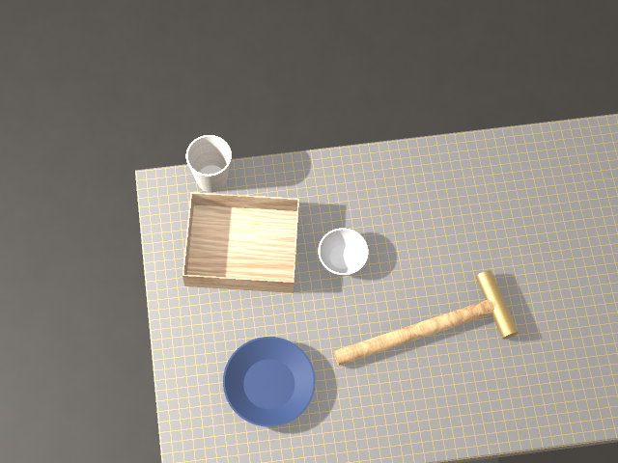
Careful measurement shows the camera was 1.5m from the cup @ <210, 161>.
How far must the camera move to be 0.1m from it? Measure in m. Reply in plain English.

It works out to 1.4m.

